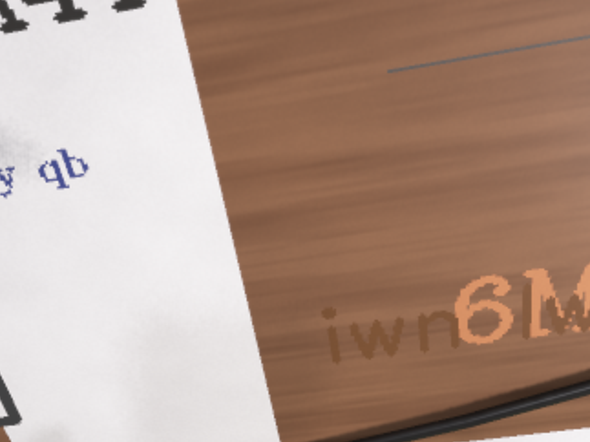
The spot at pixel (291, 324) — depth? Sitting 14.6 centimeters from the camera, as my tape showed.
14.6 centimeters
